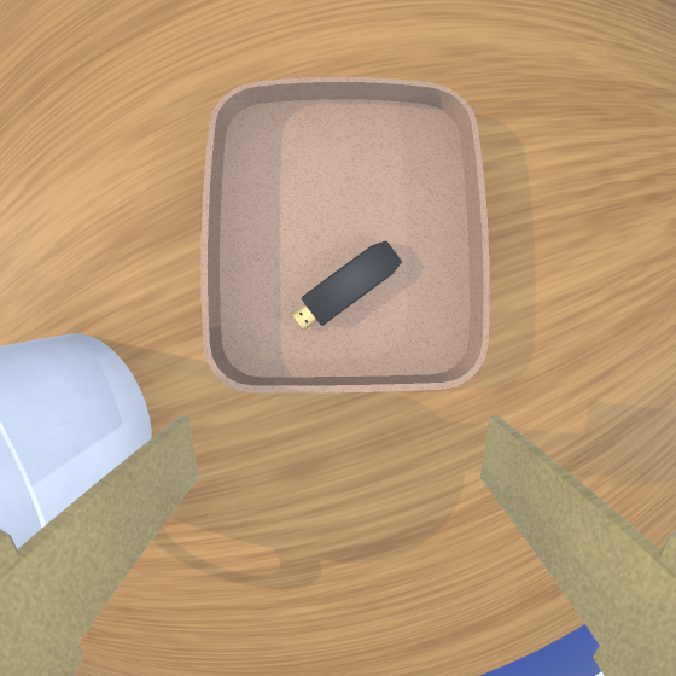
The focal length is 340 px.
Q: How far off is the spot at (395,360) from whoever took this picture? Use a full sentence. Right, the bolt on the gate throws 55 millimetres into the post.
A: The spot at (395,360) is at a depth of 138 millimetres.
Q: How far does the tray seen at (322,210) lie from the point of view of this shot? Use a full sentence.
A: The z-distance from the camera to the tray seen at (322,210) is 131 millimetres.
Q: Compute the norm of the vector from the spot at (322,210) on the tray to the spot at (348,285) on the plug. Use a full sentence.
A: Going straight from the spot at (322,210) on the tray to the spot at (348,285) on the plug covers 33 millimetres.
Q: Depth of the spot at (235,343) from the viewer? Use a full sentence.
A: The camera is separated from the spot at (235,343) by 137 millimetres.
